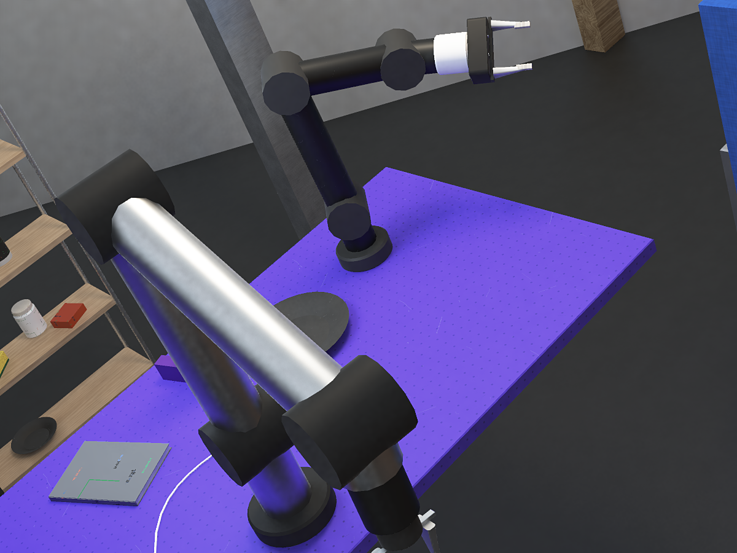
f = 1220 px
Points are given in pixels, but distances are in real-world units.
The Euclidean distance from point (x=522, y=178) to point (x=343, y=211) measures 1.79 m.
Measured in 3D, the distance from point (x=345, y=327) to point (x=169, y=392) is 0.36 m.
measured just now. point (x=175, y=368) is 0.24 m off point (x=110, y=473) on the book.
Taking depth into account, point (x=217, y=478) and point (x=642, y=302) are 1.65 m apart.
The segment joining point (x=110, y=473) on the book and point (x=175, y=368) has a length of 0.24 m.
